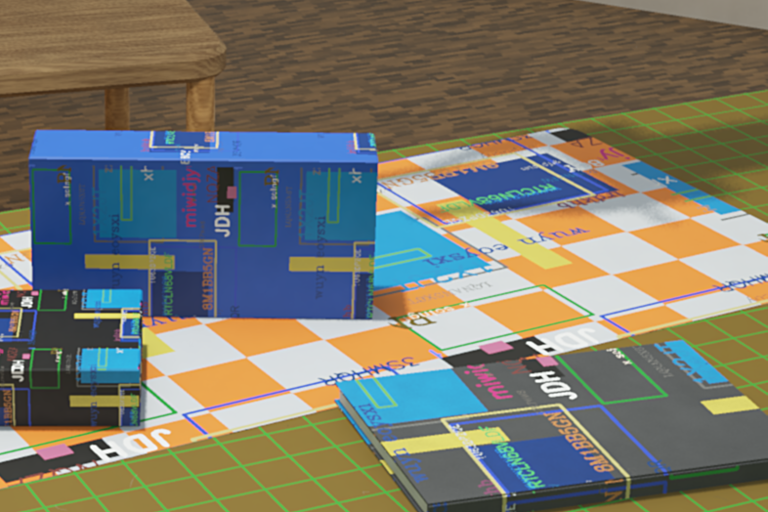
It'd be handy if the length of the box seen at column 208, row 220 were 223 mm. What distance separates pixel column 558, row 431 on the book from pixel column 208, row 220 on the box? Approx. 212 mm
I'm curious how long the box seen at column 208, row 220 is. Approx. 169 mm
